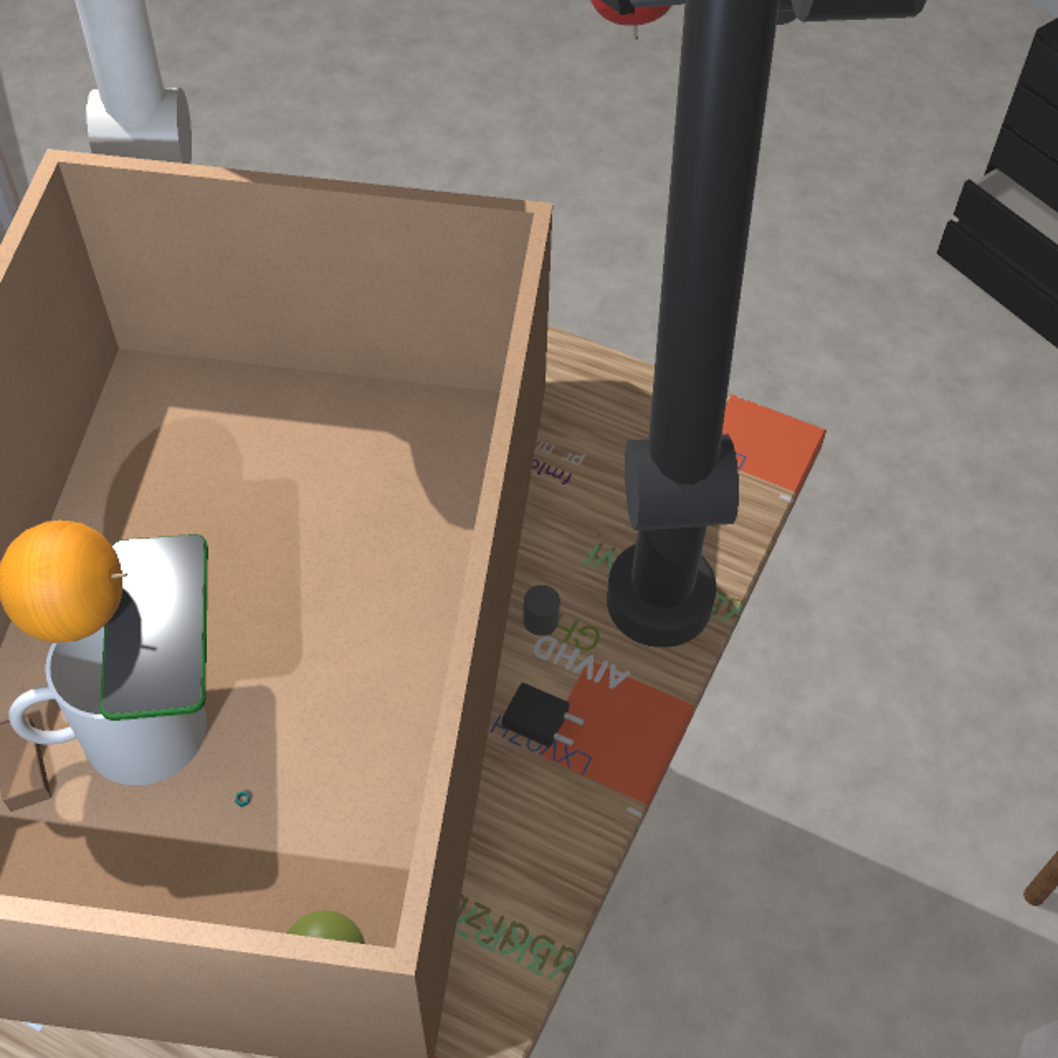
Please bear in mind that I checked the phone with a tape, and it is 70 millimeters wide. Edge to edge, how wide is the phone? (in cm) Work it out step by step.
Real span ≈ 7.0 cm (as stated)
So the width is 7.0 cm.
